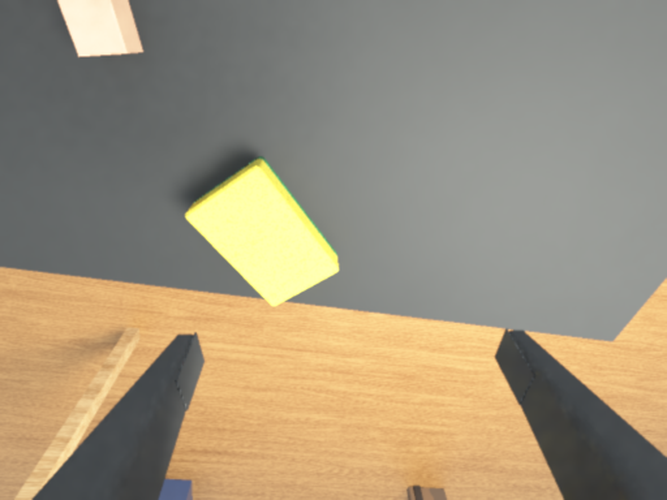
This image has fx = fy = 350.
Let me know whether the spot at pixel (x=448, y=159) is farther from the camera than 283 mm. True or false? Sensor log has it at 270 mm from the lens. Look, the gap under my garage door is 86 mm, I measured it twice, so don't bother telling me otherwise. false
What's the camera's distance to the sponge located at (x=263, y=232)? Depth: 268 mm.
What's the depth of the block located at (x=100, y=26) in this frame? That's 198 mm.
